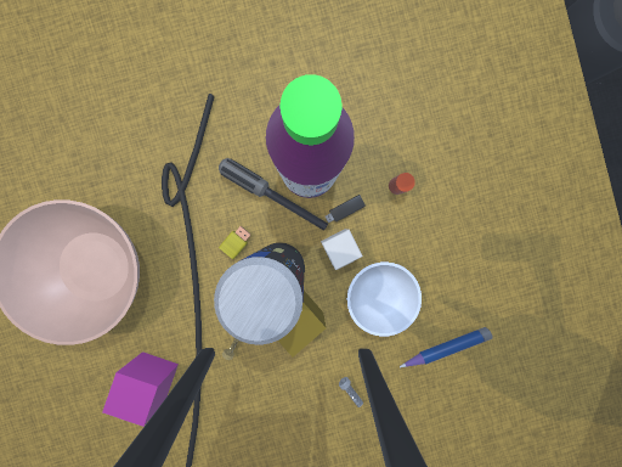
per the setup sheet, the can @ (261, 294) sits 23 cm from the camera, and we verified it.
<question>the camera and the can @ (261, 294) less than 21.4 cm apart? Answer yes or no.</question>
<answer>no</answer>
